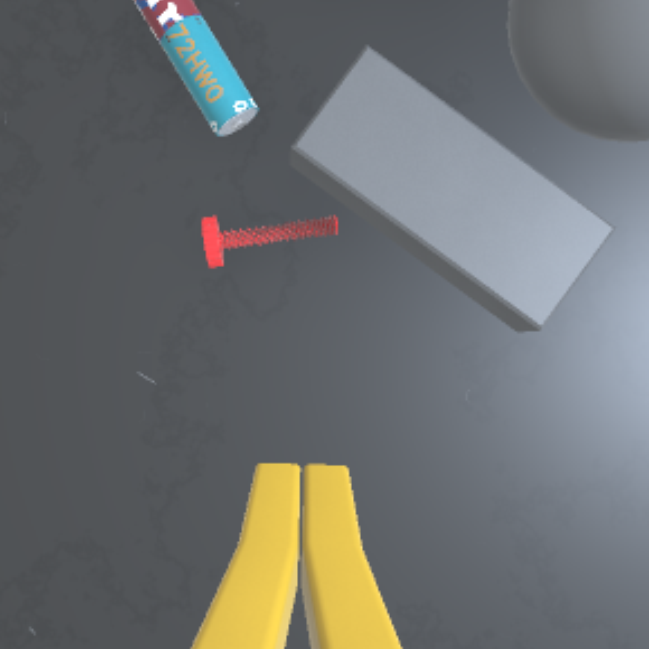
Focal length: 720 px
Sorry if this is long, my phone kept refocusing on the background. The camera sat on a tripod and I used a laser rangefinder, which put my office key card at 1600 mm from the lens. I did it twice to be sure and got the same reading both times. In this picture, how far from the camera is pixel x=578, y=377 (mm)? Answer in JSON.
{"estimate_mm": 219}
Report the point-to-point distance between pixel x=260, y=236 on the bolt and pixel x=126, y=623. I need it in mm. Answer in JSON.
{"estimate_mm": 120}
